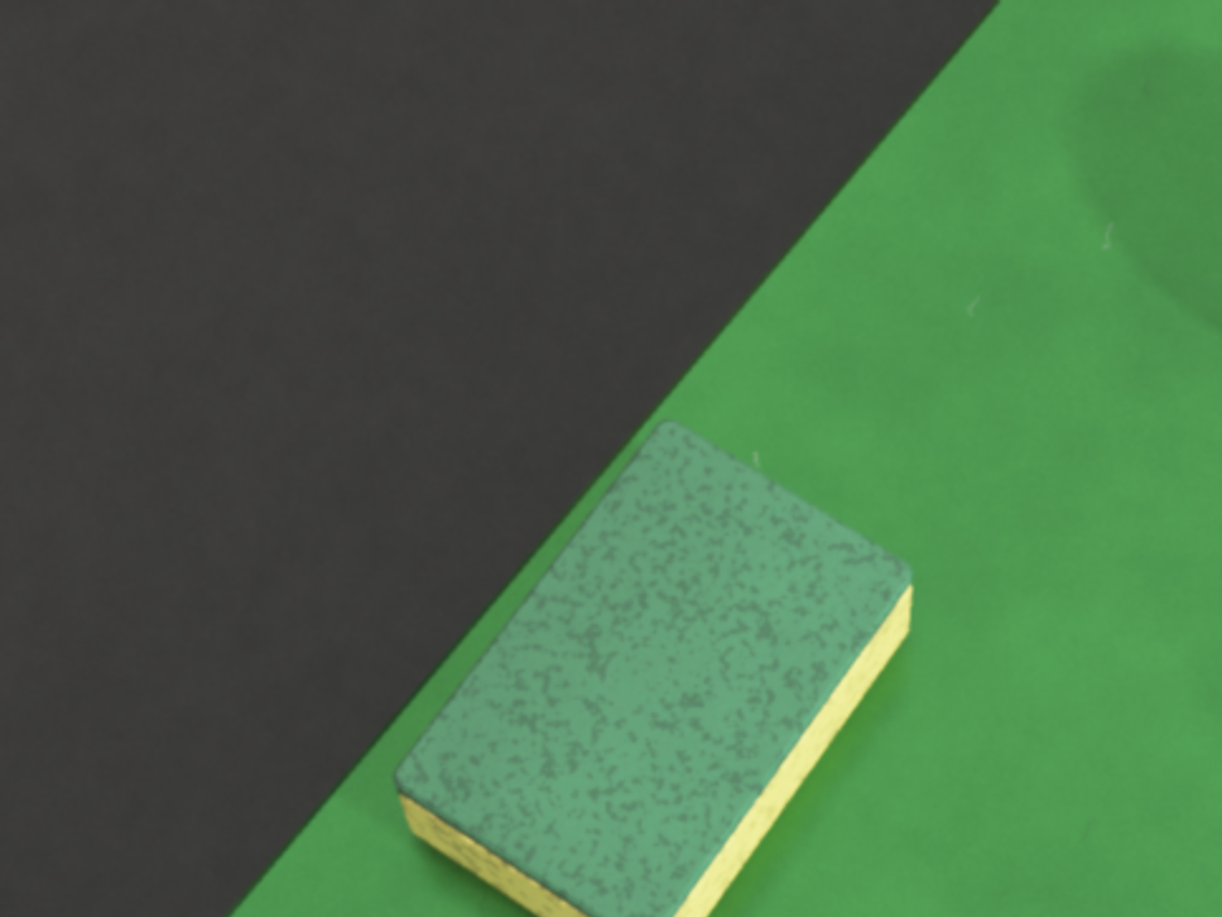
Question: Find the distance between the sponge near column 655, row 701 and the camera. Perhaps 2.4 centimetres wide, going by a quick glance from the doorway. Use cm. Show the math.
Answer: Real span ≈ 7.4 cm
Edges: (524, 600), (791, 790)
Span in the image = √((791 − 524)² + (790 − 600)²) = 328 px
Focal length ≈ 3220 px
Depth = focal length × real span ÷ span in the image = 3220 × 7.4 ÷ 328 = 72.6 cm
